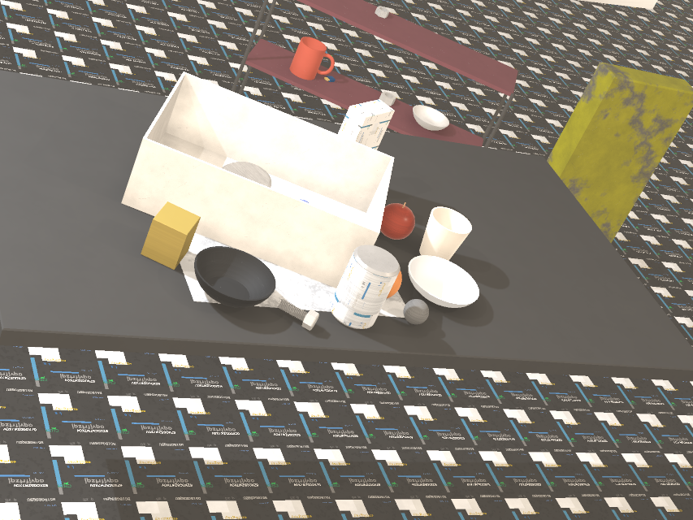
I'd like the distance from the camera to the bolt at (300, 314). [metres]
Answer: 1.8 m
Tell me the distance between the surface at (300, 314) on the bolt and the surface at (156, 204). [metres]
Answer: 0.29 m
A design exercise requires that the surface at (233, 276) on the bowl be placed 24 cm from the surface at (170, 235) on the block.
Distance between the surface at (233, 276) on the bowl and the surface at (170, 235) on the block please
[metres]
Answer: 0.12 m
